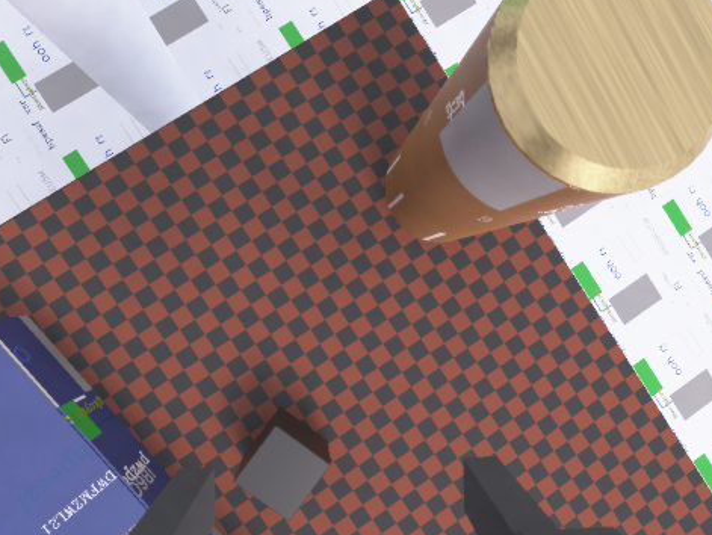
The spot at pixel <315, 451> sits 7.5 inches from the camera.
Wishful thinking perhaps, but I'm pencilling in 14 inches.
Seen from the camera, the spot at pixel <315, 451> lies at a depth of 7.5 inches.
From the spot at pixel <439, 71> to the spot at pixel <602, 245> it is 38.2 inches.
